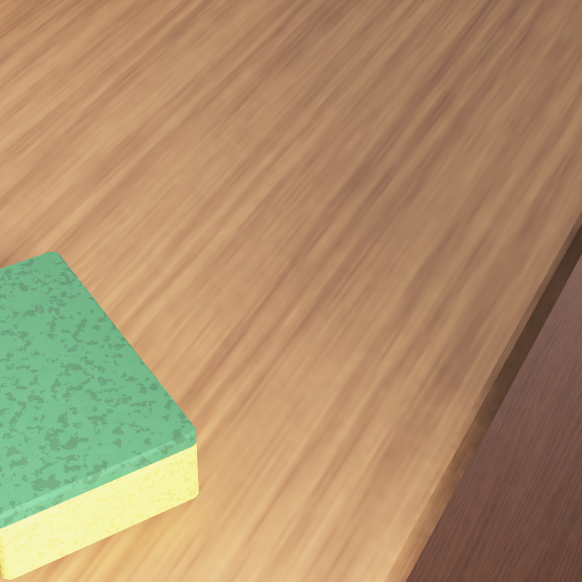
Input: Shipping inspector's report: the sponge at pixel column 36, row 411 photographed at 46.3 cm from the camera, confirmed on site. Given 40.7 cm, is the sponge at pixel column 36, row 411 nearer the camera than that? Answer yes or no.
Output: No
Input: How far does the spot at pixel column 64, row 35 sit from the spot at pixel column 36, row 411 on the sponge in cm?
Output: 33.4 cm
